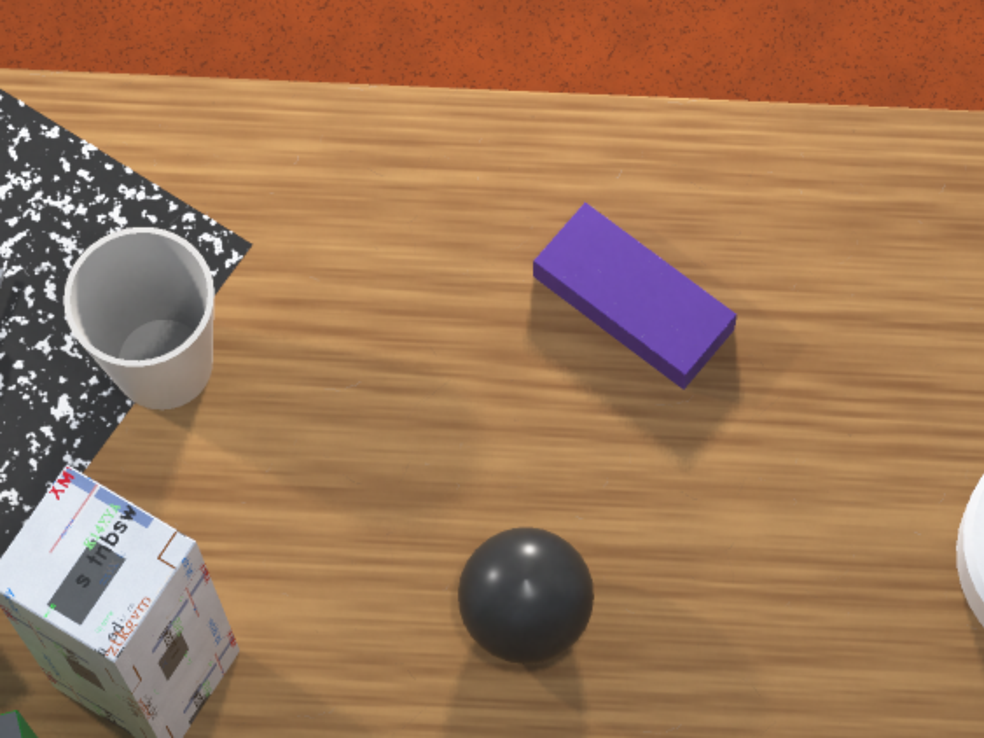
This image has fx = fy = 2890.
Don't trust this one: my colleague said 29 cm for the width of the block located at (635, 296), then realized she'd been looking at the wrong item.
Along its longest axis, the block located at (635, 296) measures 10 cm.
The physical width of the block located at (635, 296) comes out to 5 cm.
